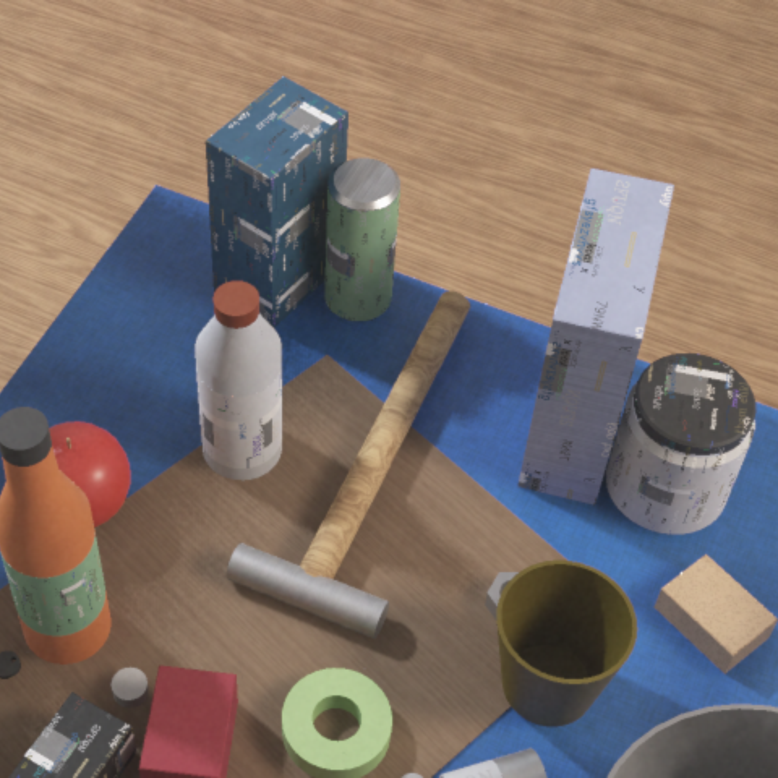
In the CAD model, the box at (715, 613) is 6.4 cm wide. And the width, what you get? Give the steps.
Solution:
True span = 6.4 cm (from the question)
So the width is 6.4 cm.
